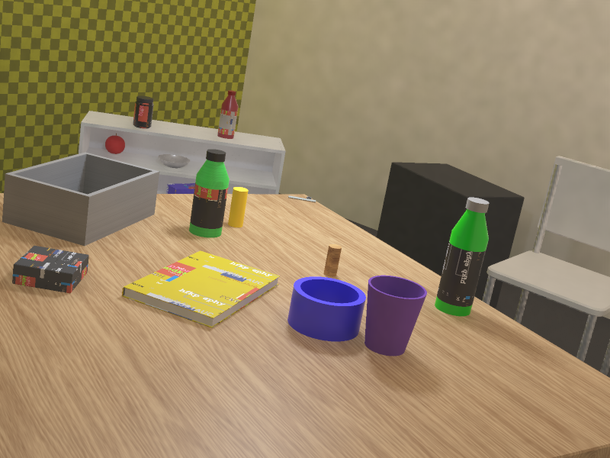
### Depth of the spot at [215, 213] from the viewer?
about 51.8 inches

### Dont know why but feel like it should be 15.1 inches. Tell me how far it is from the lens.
about 51.8 inches

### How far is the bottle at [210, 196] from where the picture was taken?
about 51.3 inches

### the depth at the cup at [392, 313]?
about 39.2 inches

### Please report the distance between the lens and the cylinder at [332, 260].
about 49 inches

